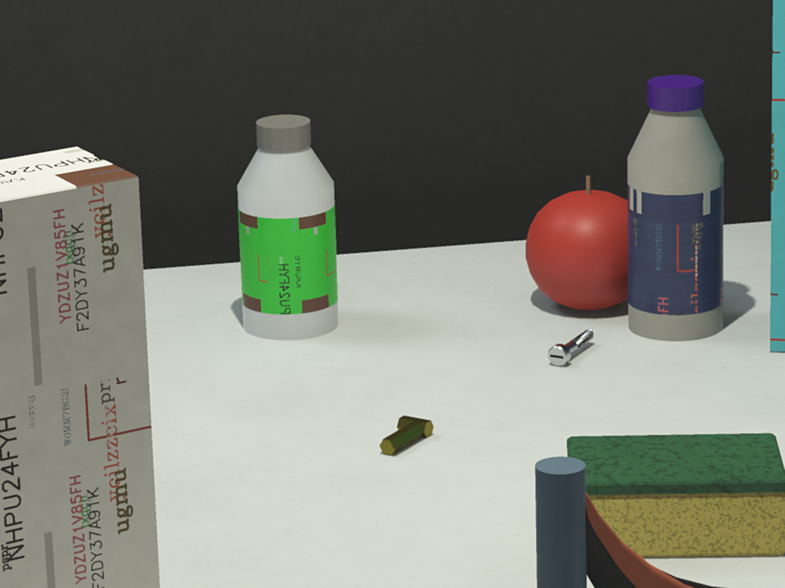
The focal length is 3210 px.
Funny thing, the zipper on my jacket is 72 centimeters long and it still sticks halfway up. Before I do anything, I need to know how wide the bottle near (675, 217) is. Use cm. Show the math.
Depth: about 173.7 cm
Opposite edges: (628, 208), (723, 208)
Apparent span = 723 - 628 = 95 px
Physical span = depth * apparent span / focal length = 173.7 * 95 / 3210 = 5.1 cm
